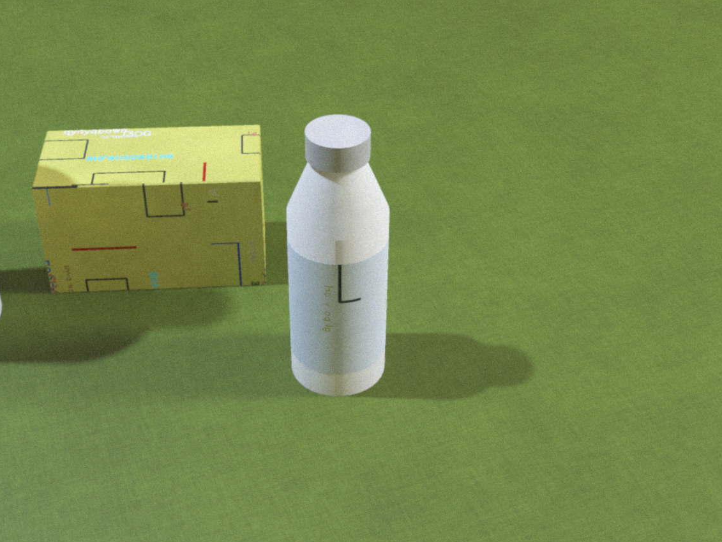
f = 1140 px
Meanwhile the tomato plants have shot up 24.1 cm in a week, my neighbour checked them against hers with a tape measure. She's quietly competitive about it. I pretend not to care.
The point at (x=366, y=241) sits 53 cm from the camera.
